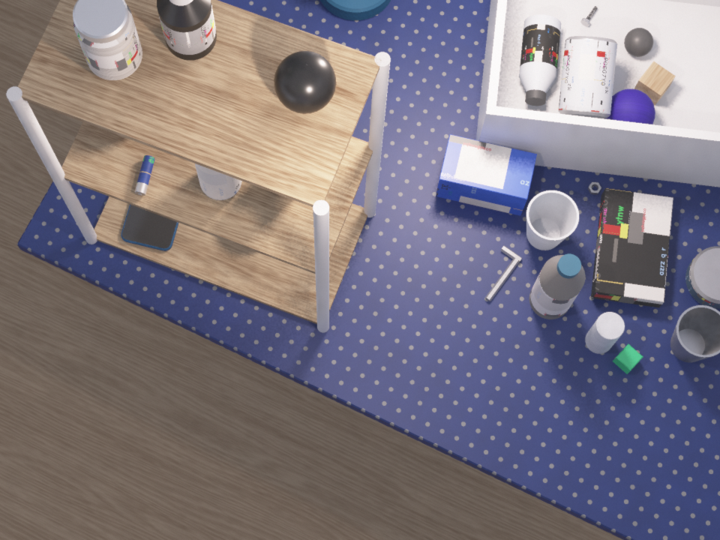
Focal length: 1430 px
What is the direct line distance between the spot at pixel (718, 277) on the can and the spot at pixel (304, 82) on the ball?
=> About 0.8 m.
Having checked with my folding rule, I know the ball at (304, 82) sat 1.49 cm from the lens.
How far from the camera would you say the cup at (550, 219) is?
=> About 2.08 m.
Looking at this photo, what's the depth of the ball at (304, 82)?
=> Roughly 1.49 m. The 1.49 cm figure must have the wrong number or unit.
